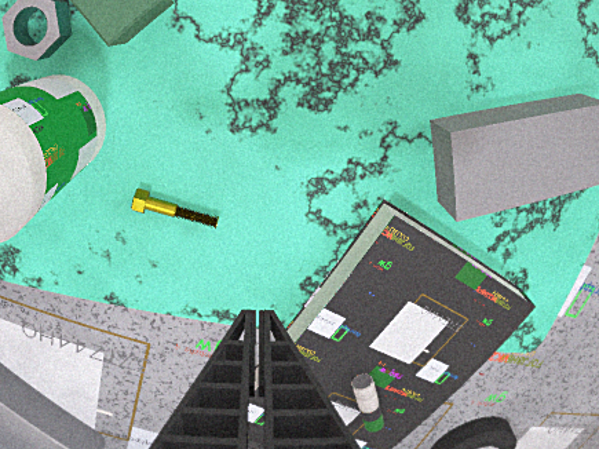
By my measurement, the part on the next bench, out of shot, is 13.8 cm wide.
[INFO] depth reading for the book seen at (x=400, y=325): 26.8 cm
